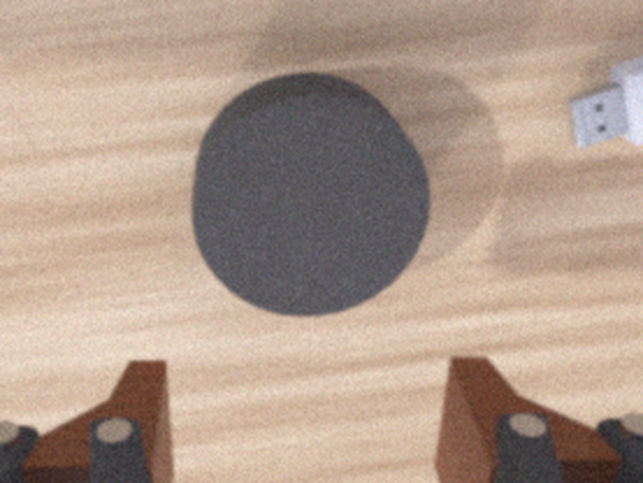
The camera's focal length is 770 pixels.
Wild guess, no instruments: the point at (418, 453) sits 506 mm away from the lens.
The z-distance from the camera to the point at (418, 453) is 236 mm.
